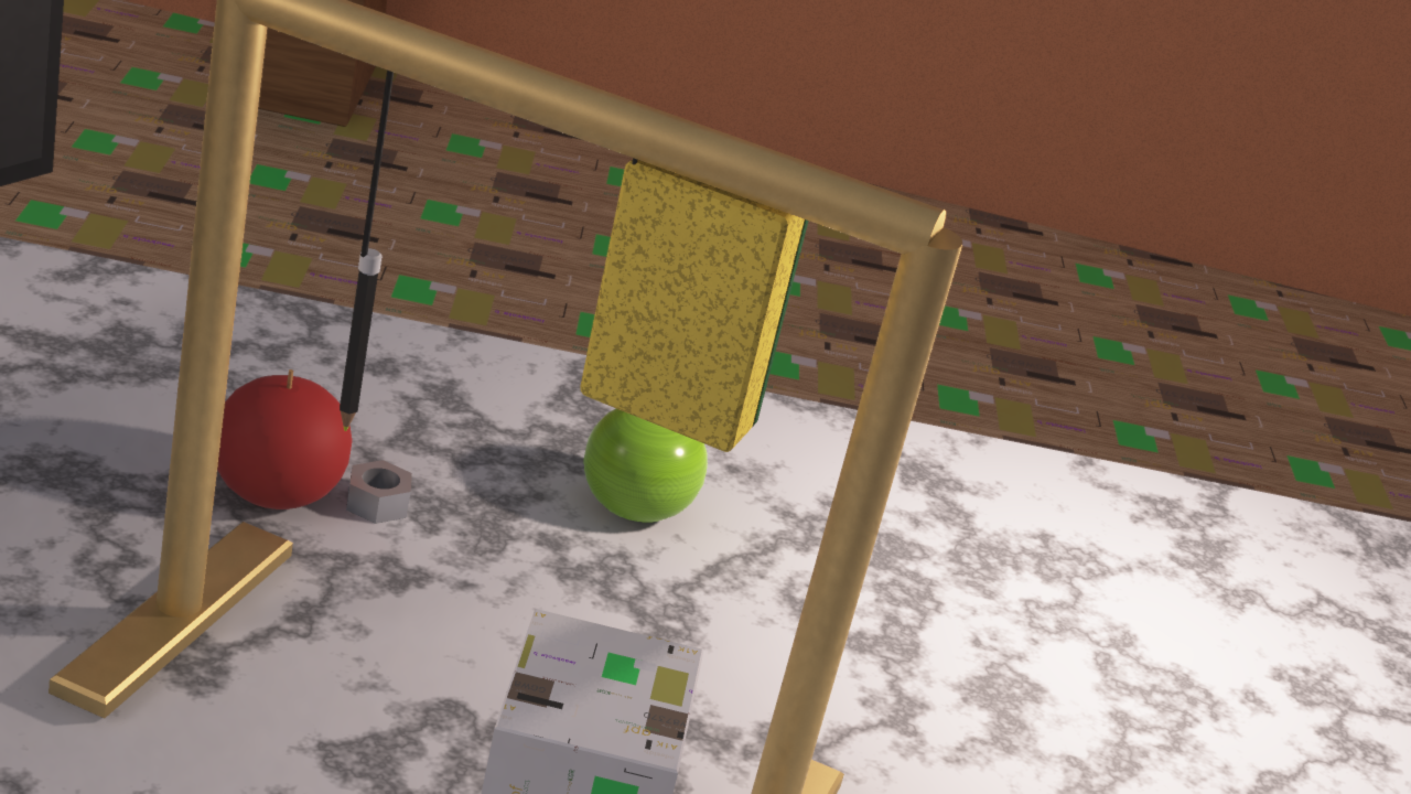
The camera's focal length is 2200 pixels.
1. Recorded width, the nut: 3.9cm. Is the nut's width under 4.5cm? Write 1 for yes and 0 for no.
1
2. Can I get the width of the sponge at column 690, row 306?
9.3cm
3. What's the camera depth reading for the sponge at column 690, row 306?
109.9cm
